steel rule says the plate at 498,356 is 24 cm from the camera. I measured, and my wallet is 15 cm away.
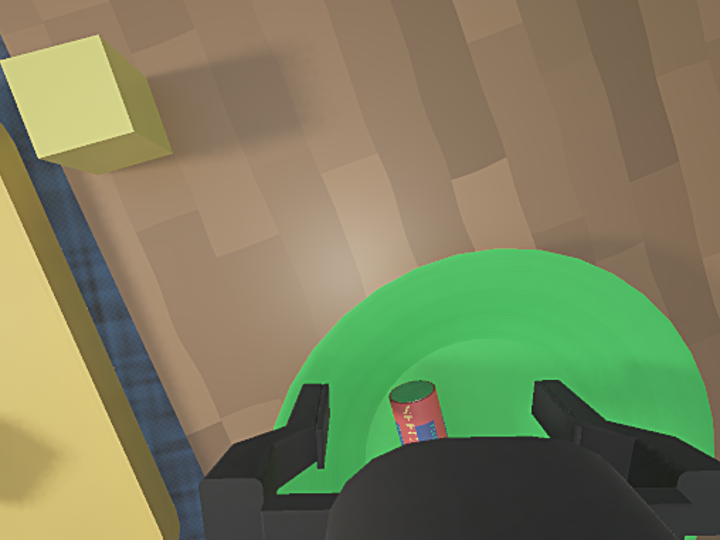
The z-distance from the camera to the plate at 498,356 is 24 cm.
